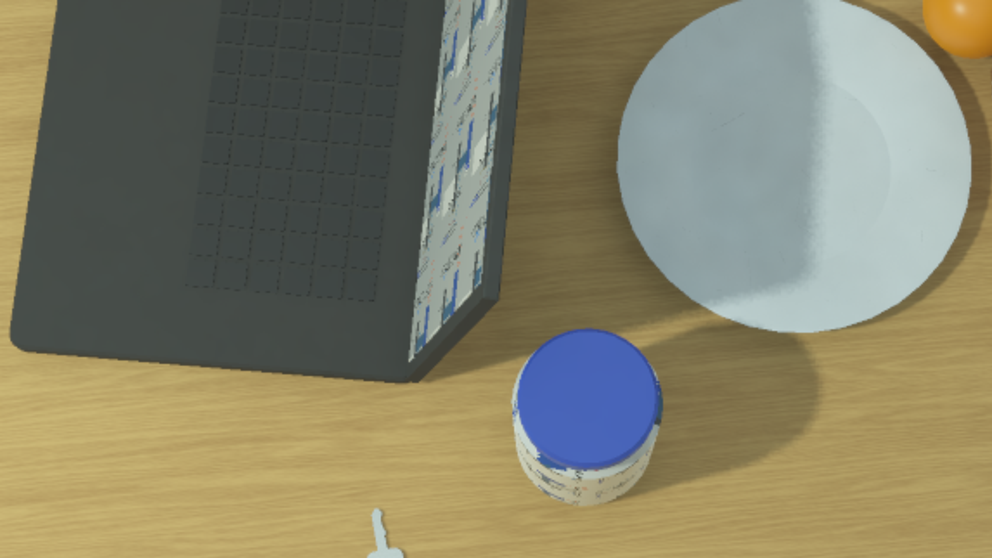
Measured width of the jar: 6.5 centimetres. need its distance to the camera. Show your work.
Actual size ≈ 6.5 cm, as given
Edges: (513, 417), (660, 417)
Size in the image = 660 - 513 = 147 px
Focal length ≈ 1840 px
Distance = focal length * actual size / size in the image = 1840 * 6.5 / 147 = 81.4 cm
